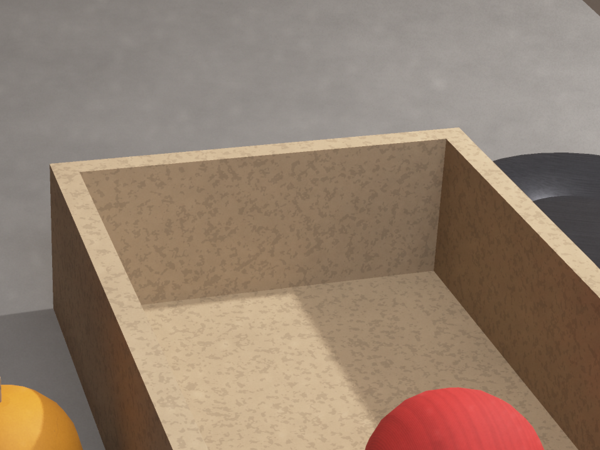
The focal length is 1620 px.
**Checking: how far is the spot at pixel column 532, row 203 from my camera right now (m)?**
0.714

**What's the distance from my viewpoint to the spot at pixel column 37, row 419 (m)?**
0.586

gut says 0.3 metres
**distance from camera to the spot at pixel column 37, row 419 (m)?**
0.586

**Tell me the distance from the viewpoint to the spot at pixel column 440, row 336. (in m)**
0.749

